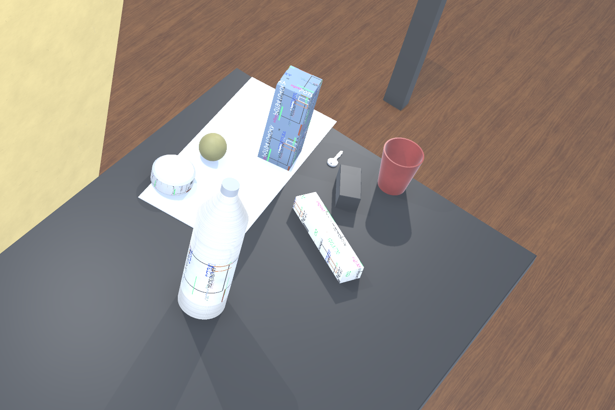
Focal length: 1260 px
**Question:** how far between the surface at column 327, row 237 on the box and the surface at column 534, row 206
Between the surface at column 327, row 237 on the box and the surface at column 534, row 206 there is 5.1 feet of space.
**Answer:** 5.1 feet

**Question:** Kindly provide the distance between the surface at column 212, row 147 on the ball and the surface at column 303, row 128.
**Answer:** about 0.6 feet

